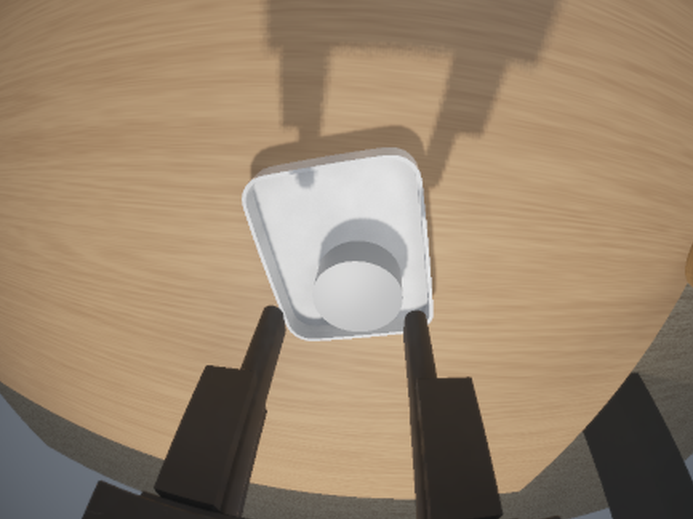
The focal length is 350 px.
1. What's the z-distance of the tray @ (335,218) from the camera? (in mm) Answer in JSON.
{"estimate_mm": 217}
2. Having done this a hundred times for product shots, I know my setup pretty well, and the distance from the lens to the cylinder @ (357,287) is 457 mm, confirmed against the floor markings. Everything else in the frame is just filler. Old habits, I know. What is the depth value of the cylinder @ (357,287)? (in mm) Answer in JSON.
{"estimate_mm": 457}
